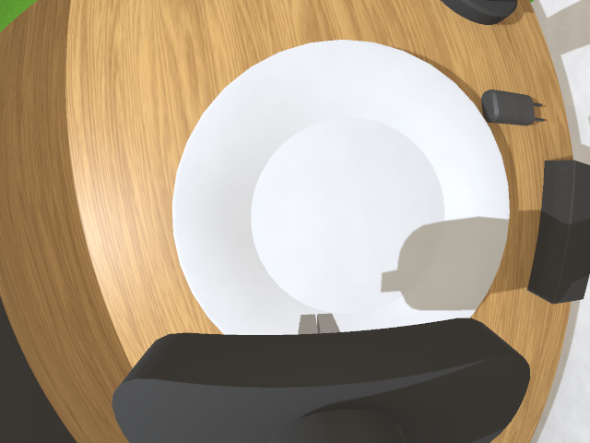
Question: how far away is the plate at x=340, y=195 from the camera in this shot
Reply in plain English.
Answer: The depth of the plate at x=340, y=195 is 18.8cm.

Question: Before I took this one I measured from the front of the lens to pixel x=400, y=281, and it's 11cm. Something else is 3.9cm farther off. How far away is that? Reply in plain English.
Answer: That comes to 14.9cm.

